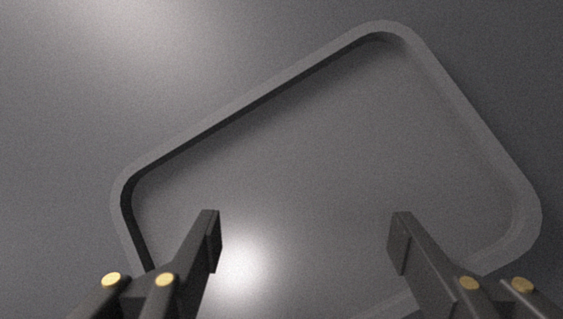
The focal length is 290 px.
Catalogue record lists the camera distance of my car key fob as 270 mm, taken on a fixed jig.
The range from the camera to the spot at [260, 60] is 161 mm.
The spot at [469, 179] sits 131 mm from the camera.
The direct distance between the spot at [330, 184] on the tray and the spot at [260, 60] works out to 78 mm.
